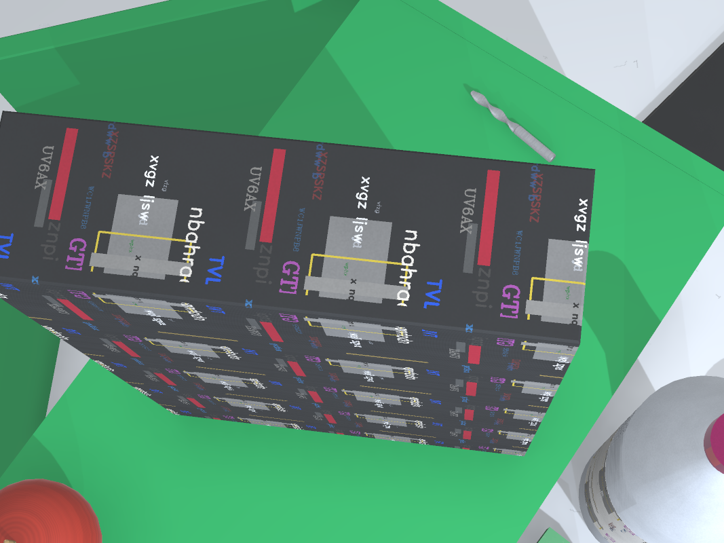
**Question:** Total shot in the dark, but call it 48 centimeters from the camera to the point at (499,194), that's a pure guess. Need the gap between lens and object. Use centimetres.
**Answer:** 37.1

